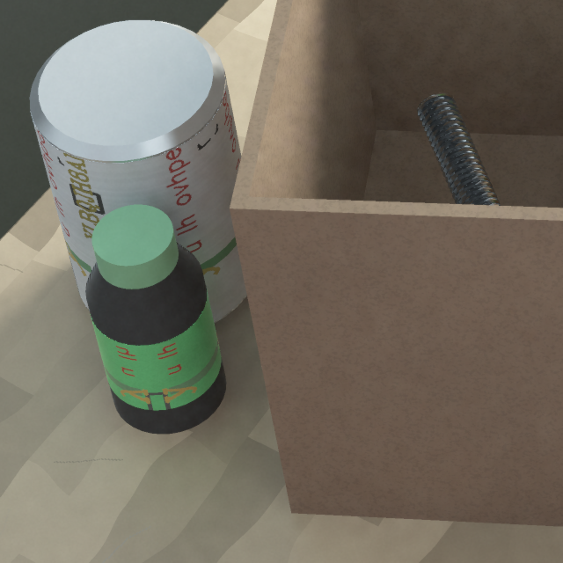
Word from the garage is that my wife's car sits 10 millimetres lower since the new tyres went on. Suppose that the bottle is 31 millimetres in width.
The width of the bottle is 31 millimetres.
